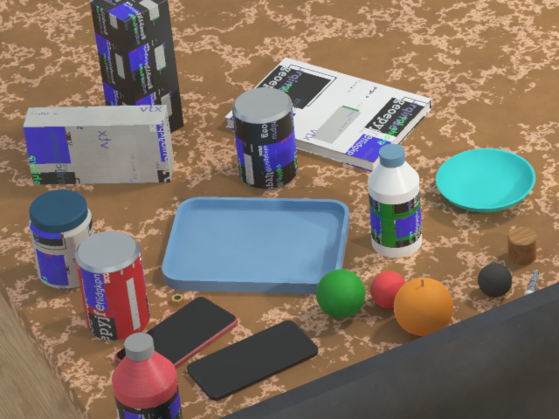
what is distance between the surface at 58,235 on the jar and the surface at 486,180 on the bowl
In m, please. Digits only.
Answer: 0.54
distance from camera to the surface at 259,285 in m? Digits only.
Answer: 2.56
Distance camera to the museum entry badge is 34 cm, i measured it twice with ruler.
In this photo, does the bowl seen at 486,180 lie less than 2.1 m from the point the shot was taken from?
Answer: Nope.
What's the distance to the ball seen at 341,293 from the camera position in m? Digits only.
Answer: 2.49
